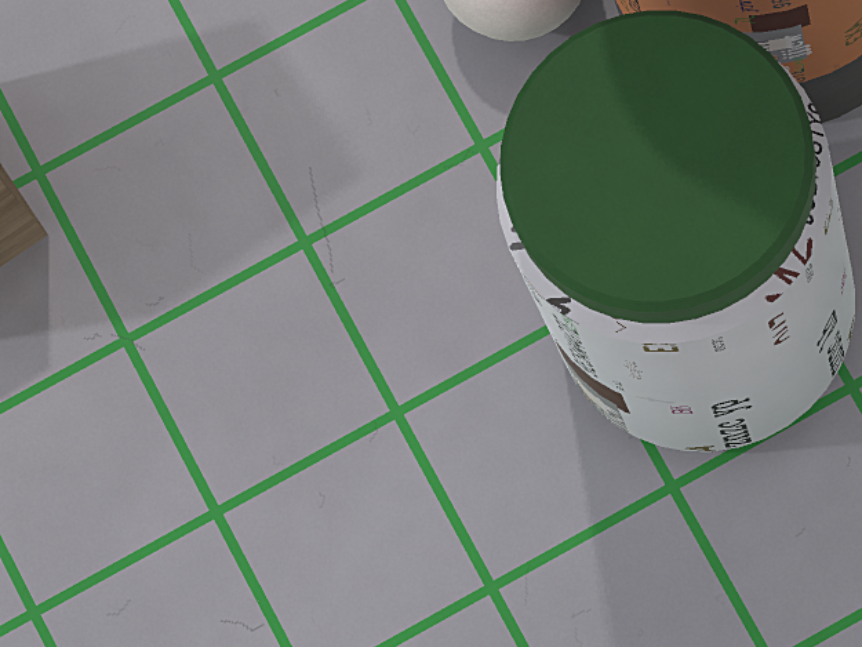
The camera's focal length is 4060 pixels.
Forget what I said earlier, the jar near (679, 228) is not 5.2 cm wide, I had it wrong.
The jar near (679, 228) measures 7.8 cm across.
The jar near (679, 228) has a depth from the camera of 95.5 cm.
